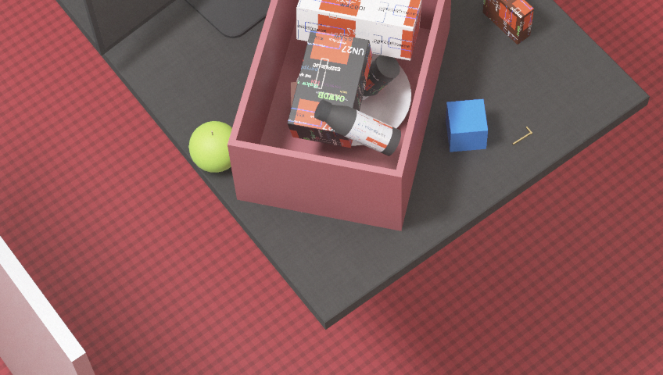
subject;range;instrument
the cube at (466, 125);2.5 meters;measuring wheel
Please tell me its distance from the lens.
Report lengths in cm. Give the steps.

Depth ≈ 250.0 cm (from the question)
There's nothing to calculate: the depth is 250.0 cm.
